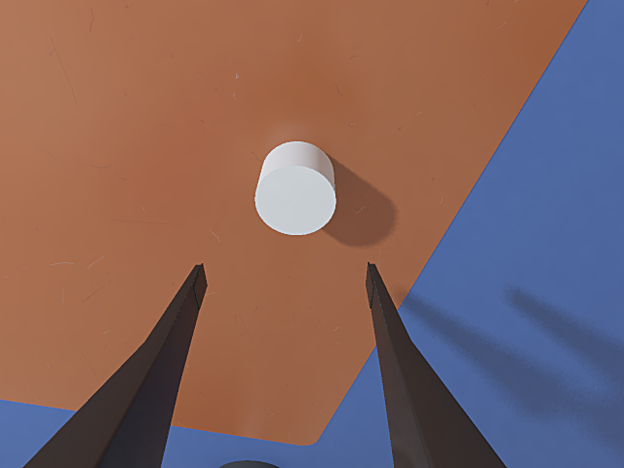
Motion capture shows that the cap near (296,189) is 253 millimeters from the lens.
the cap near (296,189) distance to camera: 253 millimeters.
